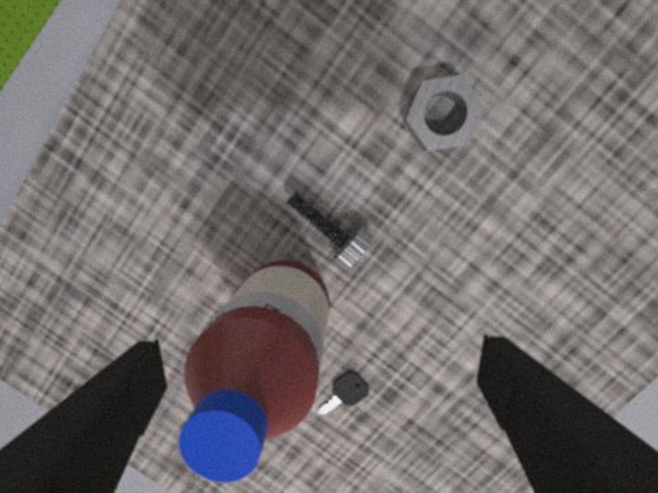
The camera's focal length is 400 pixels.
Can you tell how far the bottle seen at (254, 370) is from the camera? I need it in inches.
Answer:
around 6.5 inches
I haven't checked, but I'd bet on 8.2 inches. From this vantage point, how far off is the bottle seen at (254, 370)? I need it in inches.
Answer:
around 6.5 inches
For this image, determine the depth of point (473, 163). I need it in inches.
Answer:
around 10 inches
